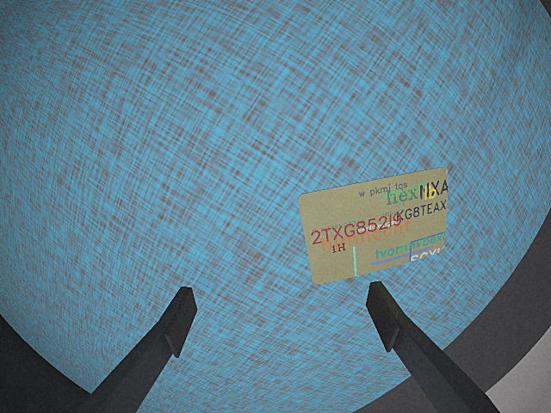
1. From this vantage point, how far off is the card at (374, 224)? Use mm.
117 mm
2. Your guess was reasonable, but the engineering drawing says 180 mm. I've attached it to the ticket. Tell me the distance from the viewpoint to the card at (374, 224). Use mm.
180 mm
